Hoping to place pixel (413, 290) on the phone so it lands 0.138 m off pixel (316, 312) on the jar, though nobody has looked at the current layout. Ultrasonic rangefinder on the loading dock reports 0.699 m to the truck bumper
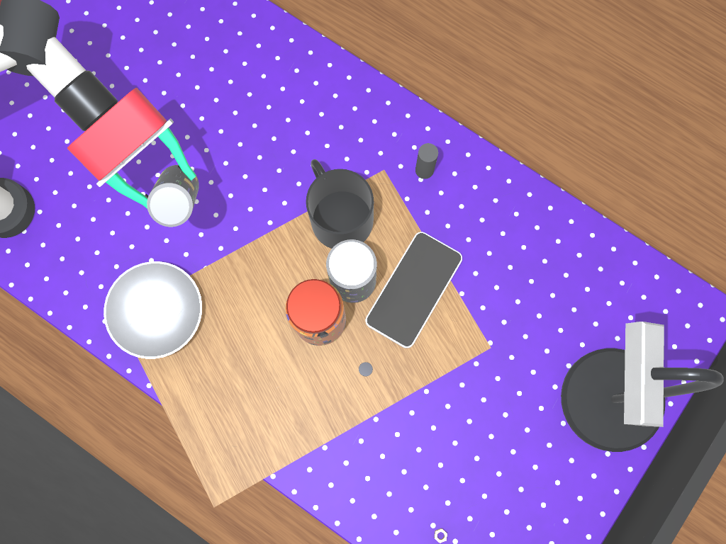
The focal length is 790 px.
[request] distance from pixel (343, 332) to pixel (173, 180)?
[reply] 0.336 m.
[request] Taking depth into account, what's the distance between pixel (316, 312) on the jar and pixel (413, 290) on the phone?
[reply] 0.189 m.
